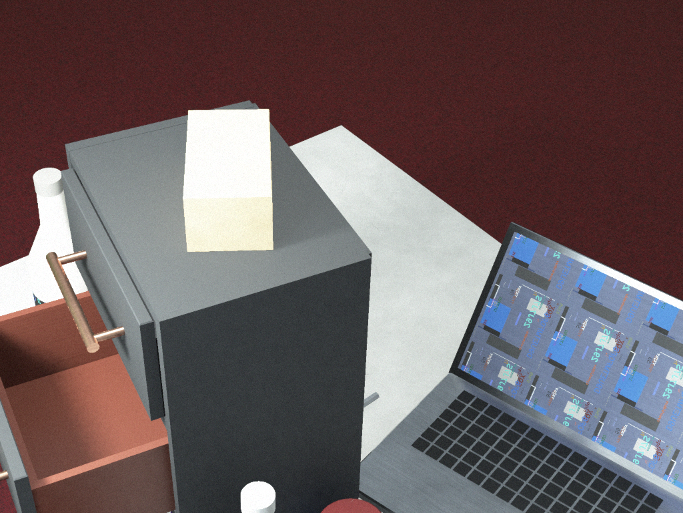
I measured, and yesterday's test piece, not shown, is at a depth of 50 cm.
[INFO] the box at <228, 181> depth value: 96.3 cm
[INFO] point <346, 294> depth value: 99.5 cm
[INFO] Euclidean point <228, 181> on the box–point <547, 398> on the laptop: 57.3 cm
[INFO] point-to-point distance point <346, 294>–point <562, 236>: 183.8 cm
